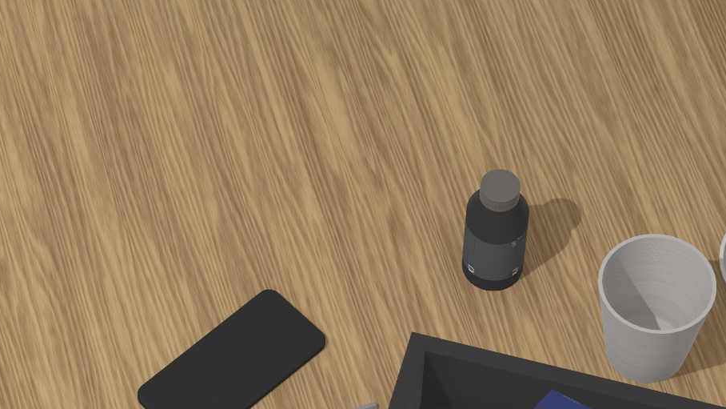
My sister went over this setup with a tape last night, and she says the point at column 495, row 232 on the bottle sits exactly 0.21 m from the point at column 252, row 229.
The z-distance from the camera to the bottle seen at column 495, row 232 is 2.45 m.
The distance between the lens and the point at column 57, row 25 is 2.65 m.
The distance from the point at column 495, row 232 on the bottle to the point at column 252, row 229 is 0.21 m.
